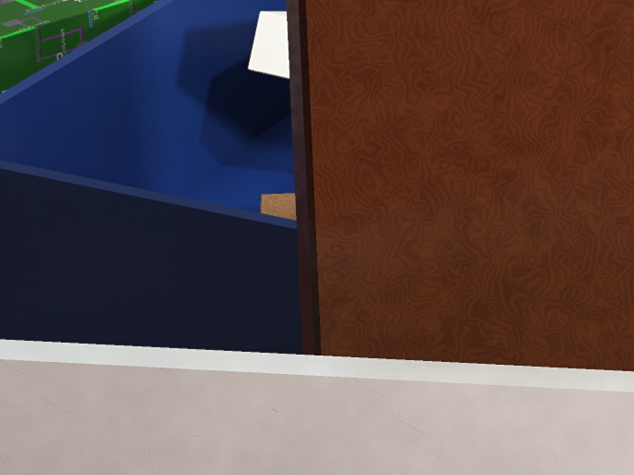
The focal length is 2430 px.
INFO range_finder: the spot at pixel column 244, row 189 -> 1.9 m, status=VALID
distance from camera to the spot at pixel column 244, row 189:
1.9 m.
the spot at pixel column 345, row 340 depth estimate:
1.15 m.
